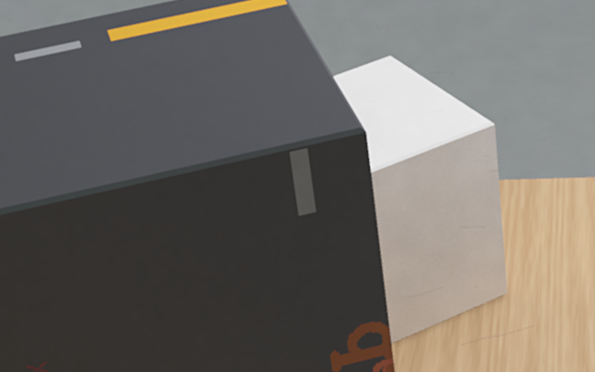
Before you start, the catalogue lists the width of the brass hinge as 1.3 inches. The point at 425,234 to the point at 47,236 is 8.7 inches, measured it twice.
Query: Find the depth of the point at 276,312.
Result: 11.3 inches
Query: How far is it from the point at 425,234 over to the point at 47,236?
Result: 8.7 inches
